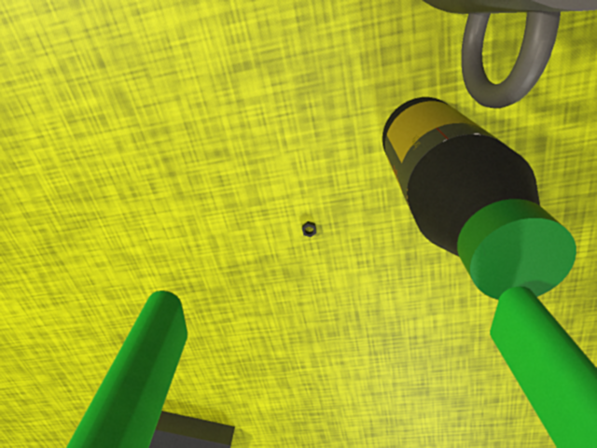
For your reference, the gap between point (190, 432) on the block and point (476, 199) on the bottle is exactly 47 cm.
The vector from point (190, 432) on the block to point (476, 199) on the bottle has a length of 47 cm.
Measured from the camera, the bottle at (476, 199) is 17 cm away.
